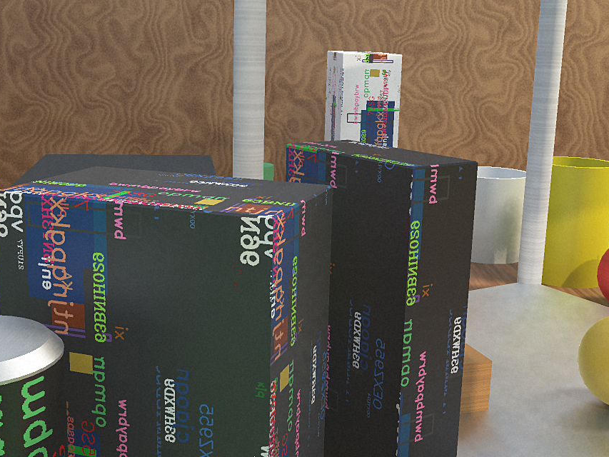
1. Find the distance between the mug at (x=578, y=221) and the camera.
about 78.8 centimeters
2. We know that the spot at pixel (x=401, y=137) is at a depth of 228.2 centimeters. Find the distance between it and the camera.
228.2 centimeters
